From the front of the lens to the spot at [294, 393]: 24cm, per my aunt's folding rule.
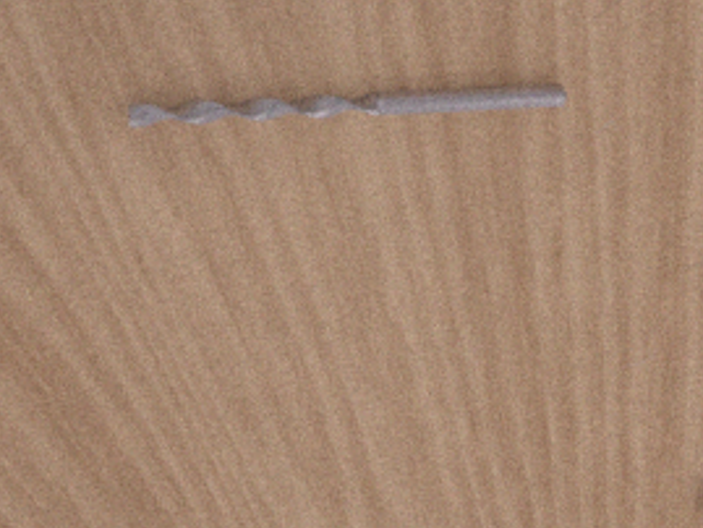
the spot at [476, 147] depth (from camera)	19cm
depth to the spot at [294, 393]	24cm
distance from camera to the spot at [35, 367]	22cm
